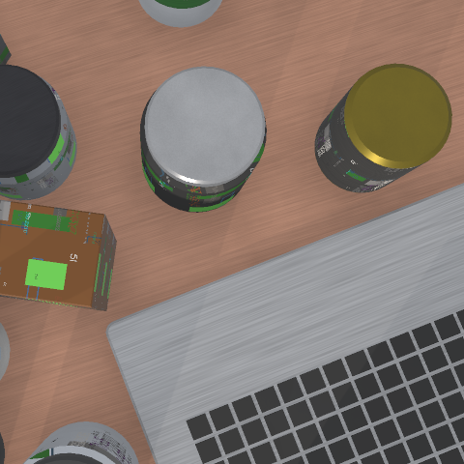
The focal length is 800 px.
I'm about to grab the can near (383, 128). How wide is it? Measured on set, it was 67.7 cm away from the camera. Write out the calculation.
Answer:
Depth ≈ 67.7 cm (given)
Opposite edges: (355, 83), (407, 172)
Size in the image = √((407 - 355)² + (172 - 83)²) = 103 px
Actual size = depth × size in the image / focal length = 67.7 × 103 / 800 = 8.7 cm
